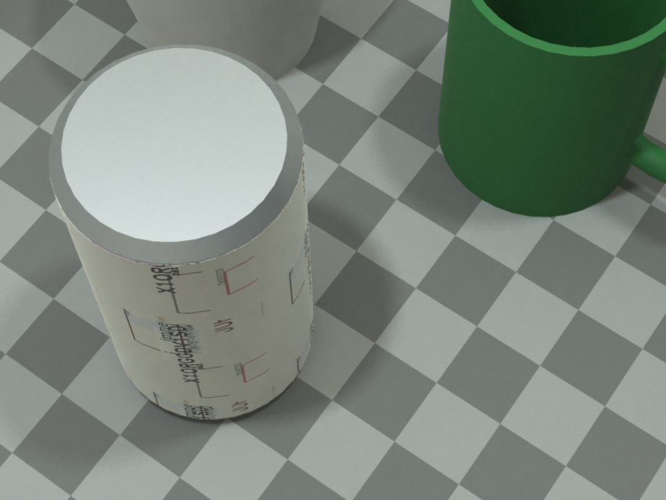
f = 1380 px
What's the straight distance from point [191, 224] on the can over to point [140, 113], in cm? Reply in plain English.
3.6 cm

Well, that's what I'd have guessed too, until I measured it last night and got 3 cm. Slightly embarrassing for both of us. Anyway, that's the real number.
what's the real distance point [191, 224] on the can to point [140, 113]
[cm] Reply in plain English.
That's given as 3 cm.

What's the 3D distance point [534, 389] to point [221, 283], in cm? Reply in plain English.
I get 11.6 cm.

